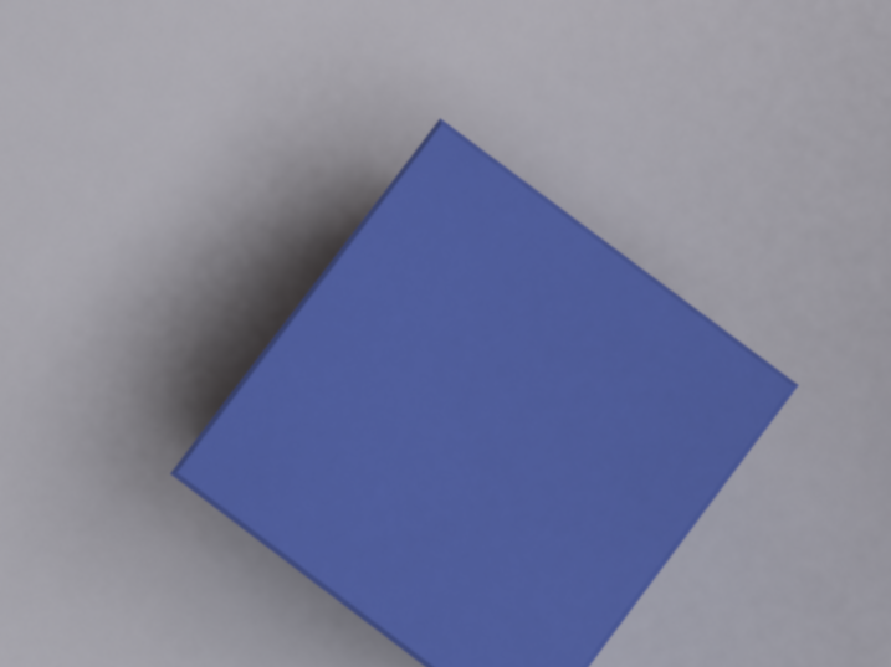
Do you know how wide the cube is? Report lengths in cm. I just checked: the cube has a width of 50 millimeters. Measured across, the cube comes to 5 cm.
